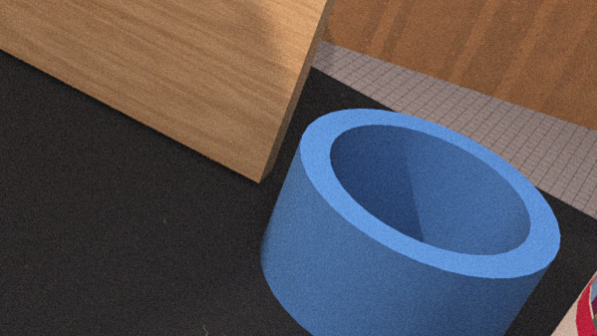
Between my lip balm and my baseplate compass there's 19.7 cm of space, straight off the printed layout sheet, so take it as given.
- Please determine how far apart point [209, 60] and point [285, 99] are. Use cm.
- 3.5 cm
